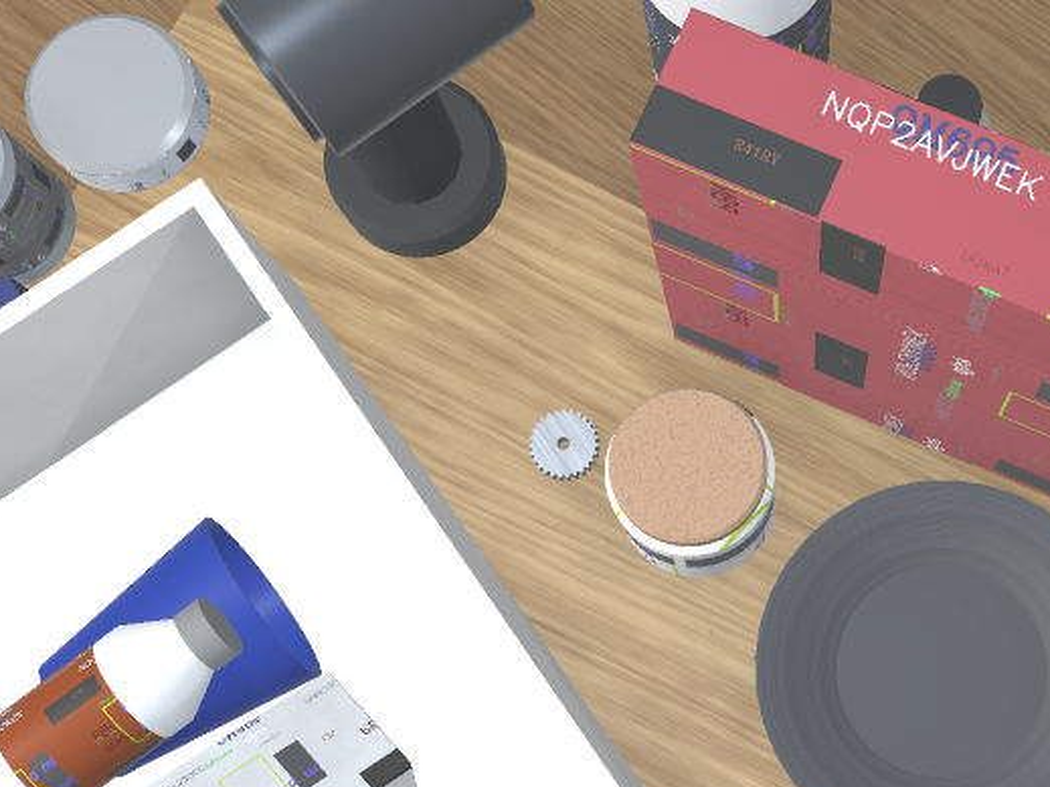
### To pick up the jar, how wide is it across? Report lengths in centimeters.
around 7.5 cm

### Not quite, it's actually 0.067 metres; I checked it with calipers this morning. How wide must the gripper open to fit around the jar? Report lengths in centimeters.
6.7 cm

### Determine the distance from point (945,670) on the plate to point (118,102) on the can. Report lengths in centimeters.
around 44.5 cm

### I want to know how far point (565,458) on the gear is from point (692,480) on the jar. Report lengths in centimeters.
around 10.8 cm

